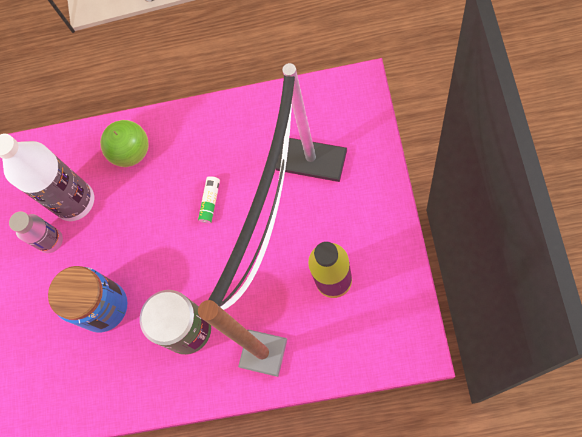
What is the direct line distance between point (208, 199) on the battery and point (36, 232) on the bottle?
257 mm.
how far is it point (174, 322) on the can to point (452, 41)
1508 mm.
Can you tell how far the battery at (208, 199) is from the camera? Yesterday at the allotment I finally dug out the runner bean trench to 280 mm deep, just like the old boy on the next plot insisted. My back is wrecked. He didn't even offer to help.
1065 mm.
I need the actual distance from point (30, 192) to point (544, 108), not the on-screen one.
1526 mm.
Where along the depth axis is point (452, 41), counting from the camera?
2106 mm.
